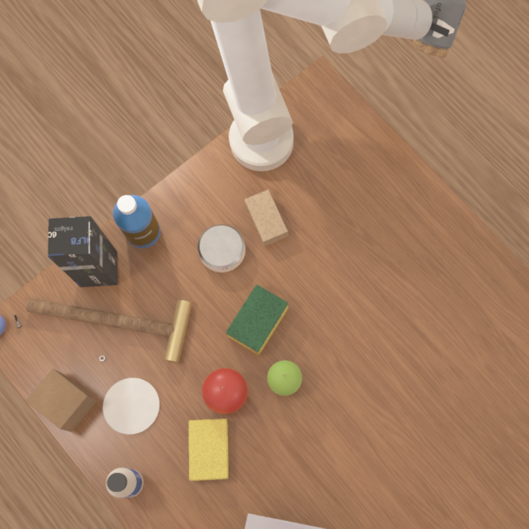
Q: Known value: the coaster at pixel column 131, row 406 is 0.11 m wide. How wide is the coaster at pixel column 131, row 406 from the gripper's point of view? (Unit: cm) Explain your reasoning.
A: True span = 11.0 cm (your figure)
No estimate is needed, so the answer is 11.0 cm.
